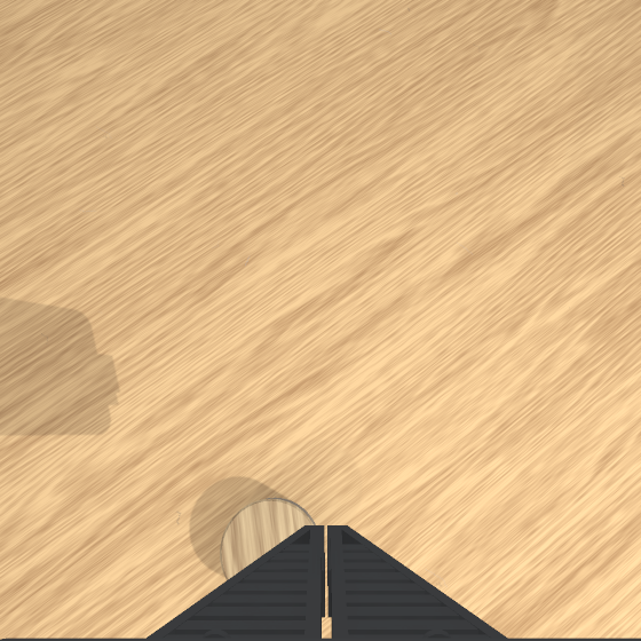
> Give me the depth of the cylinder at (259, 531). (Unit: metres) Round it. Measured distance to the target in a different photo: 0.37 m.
0.24 m
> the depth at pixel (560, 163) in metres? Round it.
0.31 m
